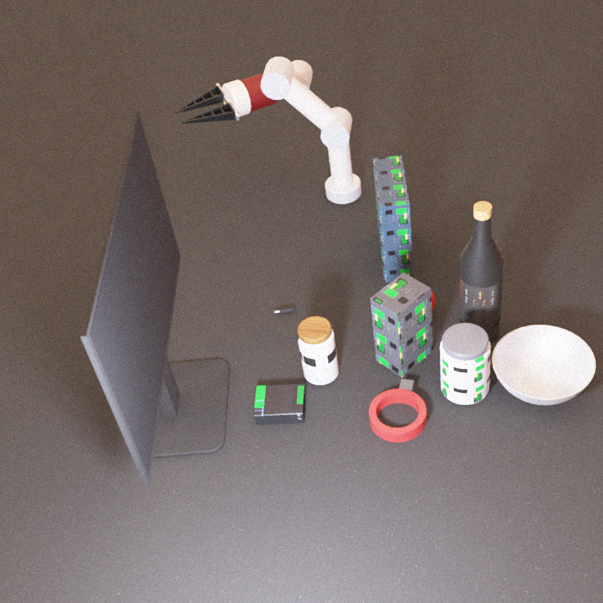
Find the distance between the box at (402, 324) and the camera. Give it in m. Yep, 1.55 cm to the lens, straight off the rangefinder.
I think there's been a mix-up: it looks like 1.55 m, not 1.55 cm.
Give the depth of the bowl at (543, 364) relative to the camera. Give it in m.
1.61 m
